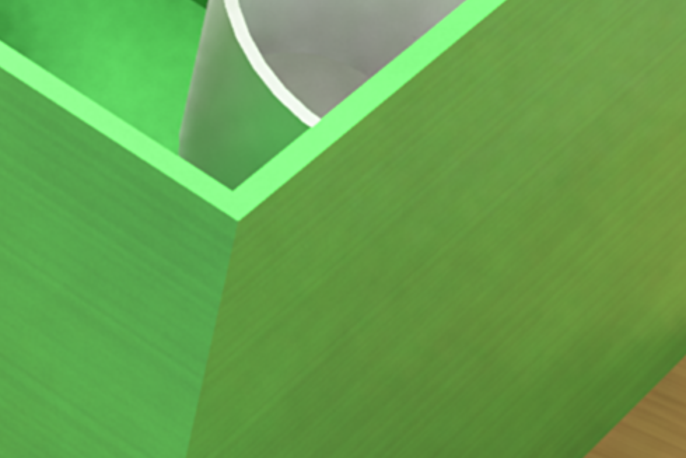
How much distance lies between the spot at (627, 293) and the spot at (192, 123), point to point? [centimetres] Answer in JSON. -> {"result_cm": 10.7}
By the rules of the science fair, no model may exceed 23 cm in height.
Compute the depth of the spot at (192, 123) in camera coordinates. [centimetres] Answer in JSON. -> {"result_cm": 86.9}
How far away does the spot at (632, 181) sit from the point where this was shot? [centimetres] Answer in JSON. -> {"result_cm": 81.9}
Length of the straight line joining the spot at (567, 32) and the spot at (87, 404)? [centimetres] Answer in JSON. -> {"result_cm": 12.1}
